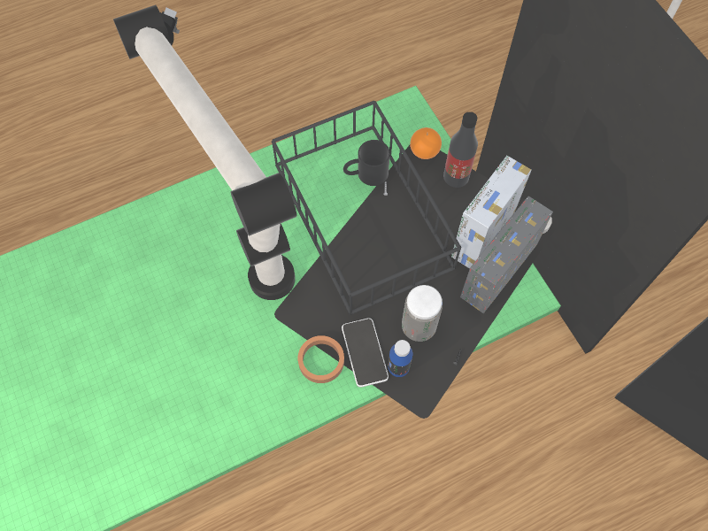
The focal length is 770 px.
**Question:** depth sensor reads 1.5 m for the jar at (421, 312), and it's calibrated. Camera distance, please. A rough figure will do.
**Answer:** 1.5 m

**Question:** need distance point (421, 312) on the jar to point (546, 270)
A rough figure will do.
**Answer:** 1 m

